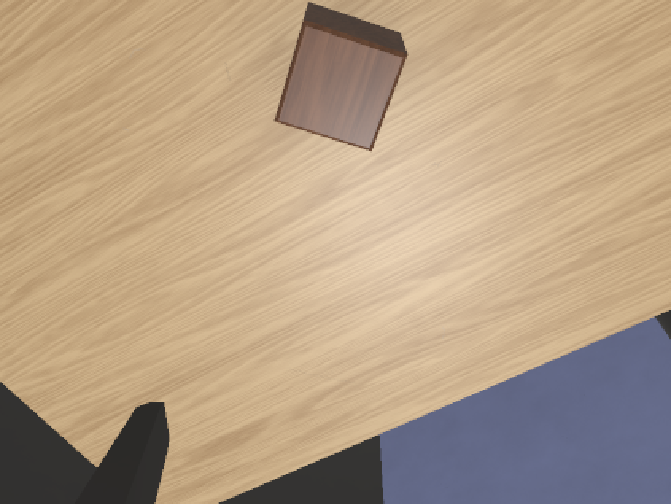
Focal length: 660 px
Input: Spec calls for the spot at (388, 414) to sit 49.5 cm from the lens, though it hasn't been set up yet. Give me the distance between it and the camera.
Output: 35.8 cm
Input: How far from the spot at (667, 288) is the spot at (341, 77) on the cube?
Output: 19.6 cm
